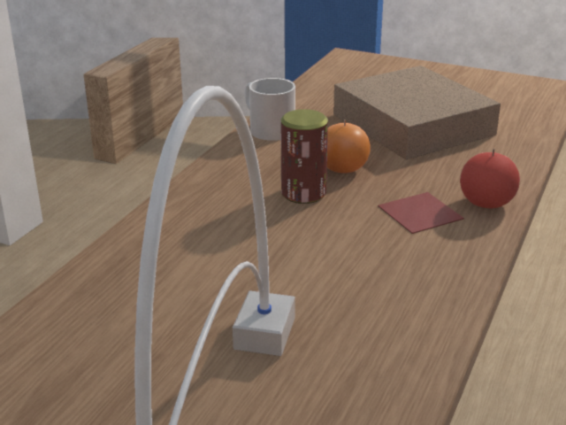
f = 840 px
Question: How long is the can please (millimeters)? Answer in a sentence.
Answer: My estimate is 133 mm.

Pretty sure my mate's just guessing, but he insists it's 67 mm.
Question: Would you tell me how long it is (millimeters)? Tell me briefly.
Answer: Looks like 133 mm.

